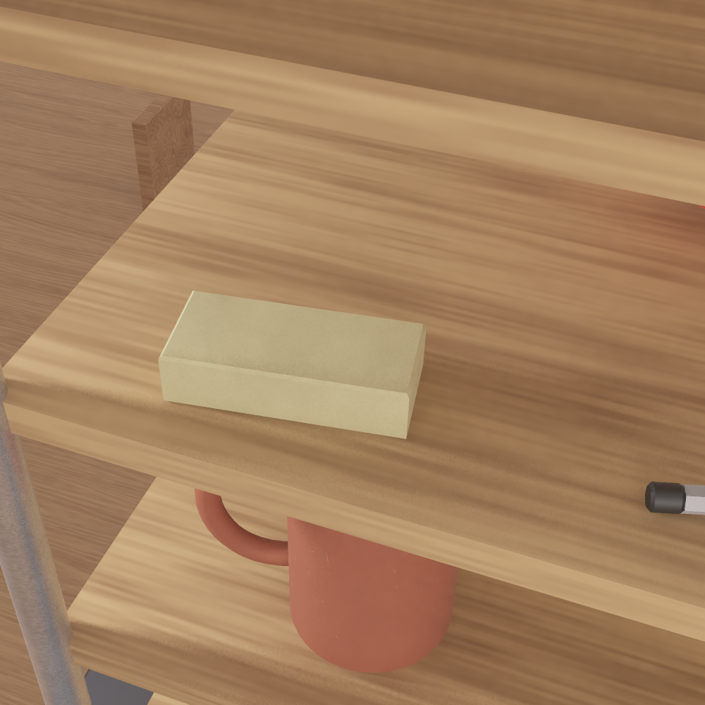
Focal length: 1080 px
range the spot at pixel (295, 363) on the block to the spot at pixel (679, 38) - 6 inches
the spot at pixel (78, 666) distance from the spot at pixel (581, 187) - 11 inches
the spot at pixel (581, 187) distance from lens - 17 inches
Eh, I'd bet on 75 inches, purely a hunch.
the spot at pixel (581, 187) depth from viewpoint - 17 inches
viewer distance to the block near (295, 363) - 13 inches
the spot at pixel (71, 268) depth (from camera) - 85 inches
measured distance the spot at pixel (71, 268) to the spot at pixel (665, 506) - 78 inches
